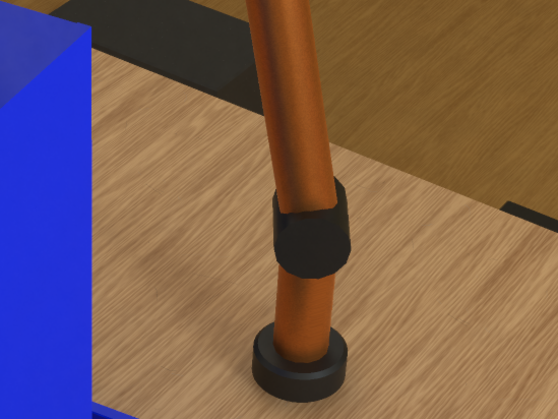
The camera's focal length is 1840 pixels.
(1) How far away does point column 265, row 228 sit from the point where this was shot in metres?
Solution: 1.86
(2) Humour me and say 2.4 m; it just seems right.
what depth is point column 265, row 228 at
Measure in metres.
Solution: 1.86
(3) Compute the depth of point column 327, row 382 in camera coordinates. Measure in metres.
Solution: 1.65
